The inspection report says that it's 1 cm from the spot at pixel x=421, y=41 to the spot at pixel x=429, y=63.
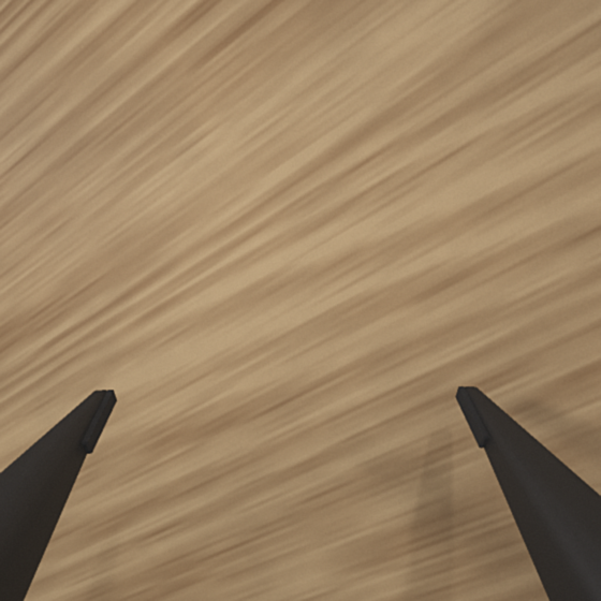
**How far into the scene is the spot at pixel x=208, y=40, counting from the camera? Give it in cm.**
18.8

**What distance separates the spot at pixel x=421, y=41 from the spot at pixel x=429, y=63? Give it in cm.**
1

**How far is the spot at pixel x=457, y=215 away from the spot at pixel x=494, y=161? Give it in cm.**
2.5

